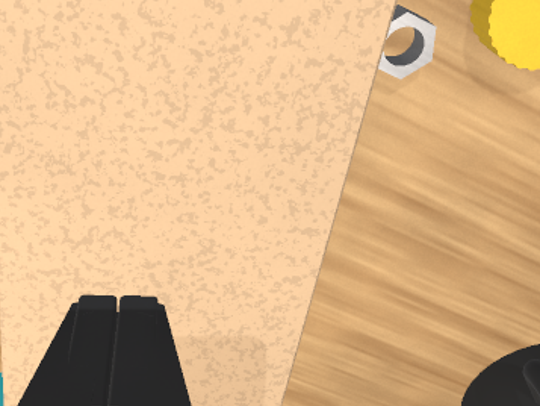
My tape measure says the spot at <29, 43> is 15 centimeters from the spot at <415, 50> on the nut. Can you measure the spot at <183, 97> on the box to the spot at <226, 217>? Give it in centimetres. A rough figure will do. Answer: Approx. 4 centimeters.
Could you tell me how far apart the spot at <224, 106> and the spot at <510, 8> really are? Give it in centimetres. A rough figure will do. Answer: Approx. 12 centimeters.
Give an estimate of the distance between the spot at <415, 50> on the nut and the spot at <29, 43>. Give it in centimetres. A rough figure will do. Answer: 15 centimeters.
